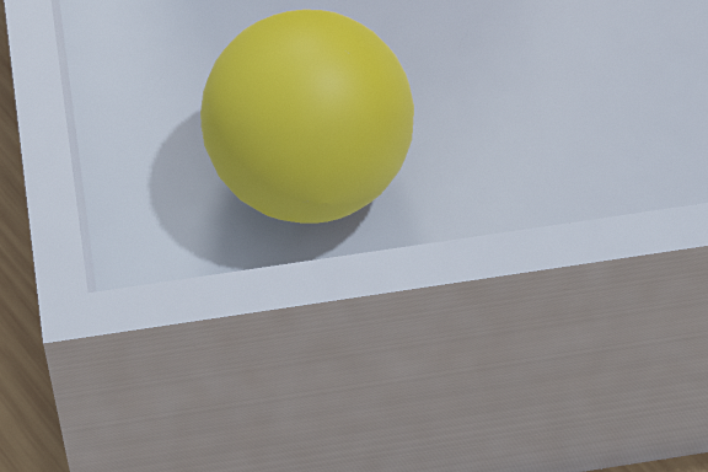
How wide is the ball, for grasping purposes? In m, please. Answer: 0.039 m
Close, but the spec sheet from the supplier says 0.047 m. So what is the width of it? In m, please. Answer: 0.047 m
